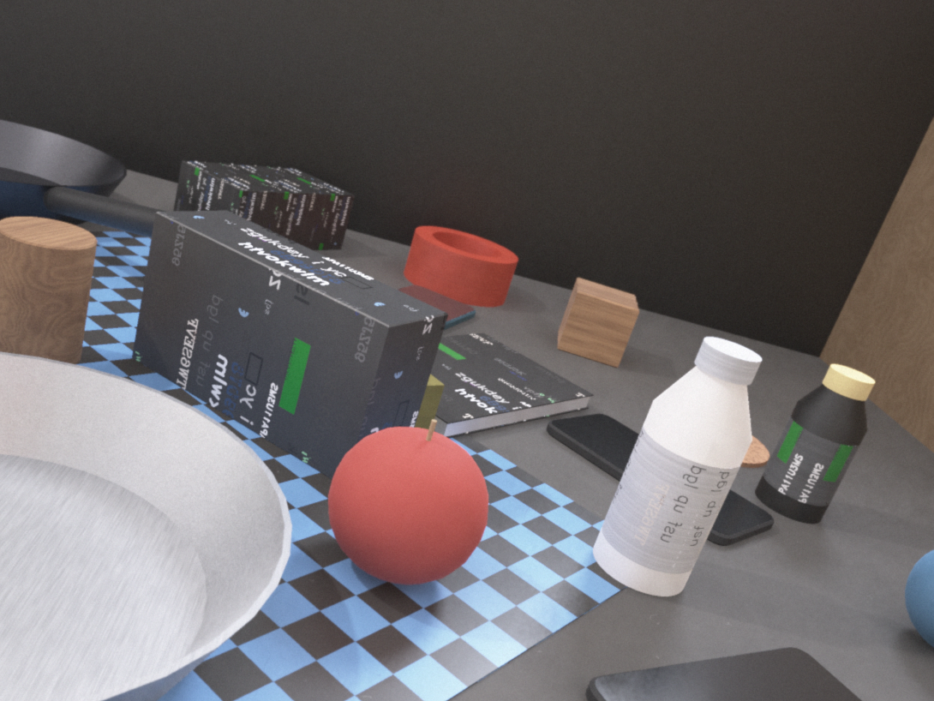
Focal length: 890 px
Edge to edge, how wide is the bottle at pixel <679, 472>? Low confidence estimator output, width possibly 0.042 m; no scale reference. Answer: 0.052 m
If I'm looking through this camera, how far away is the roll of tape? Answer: 0.887 m
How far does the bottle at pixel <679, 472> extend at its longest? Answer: 0.14 m
